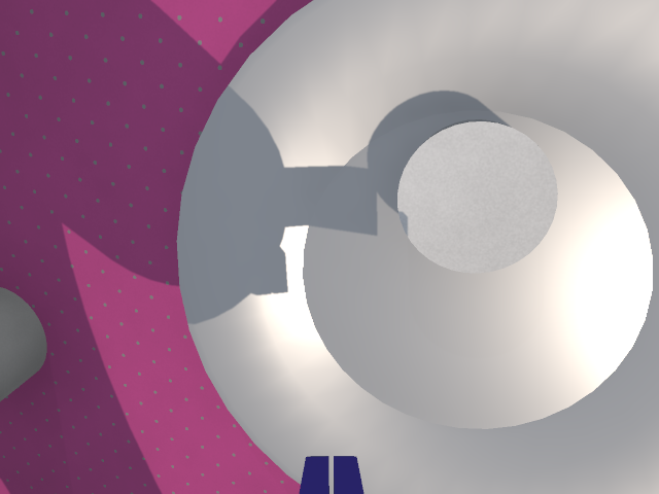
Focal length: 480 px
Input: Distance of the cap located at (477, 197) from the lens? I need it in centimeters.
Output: Approx. 13.5 centimeters
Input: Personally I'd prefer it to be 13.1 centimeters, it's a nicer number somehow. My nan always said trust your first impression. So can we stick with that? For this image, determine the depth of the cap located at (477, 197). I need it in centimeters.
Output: Approx. 13.5 centimeters
